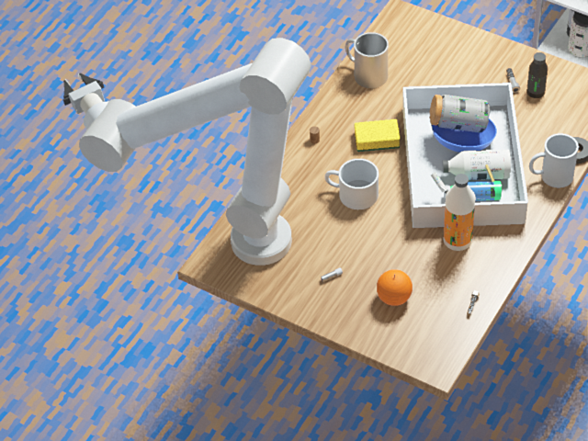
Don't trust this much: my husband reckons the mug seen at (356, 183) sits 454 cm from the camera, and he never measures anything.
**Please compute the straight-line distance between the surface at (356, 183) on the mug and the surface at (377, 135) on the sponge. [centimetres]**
14 cm

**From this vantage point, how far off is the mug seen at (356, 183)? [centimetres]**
383 cm

